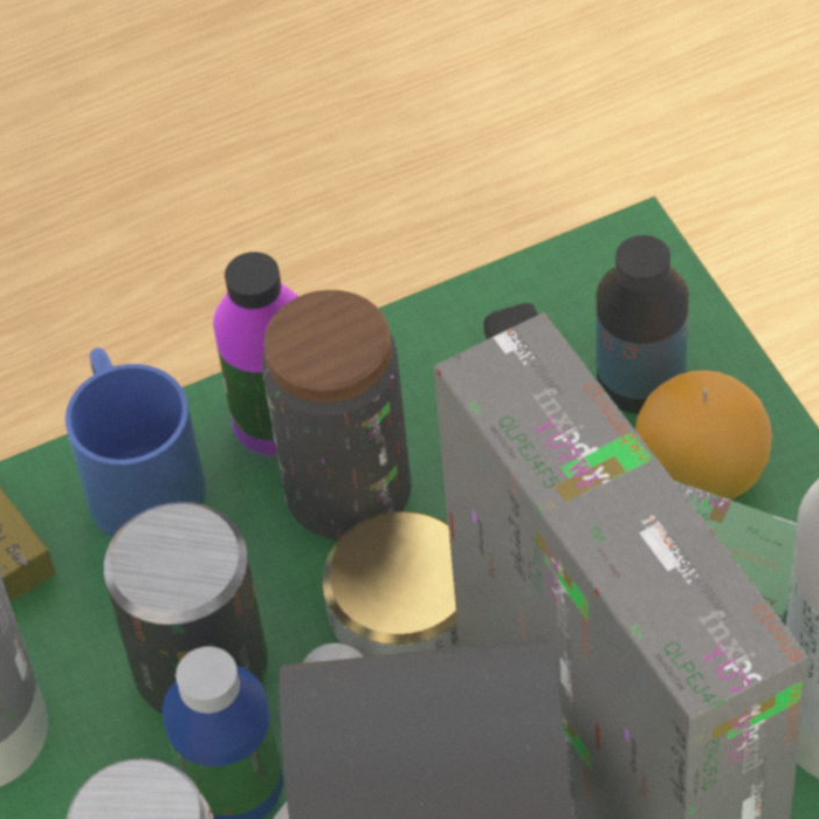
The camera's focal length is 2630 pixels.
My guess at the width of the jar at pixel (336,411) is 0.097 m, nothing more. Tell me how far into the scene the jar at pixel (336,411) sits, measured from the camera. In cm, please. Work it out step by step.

Real size: about 7.1 cm
Endpoints: (271, 424), (402, 401)
Size in pixels = sqrt((402 - 271)^2 + (424 - 401)^2) = 133 px
Distance = focal length * real size / size in pixels = 2630 * 7.1 / 133 = 140.4 cm
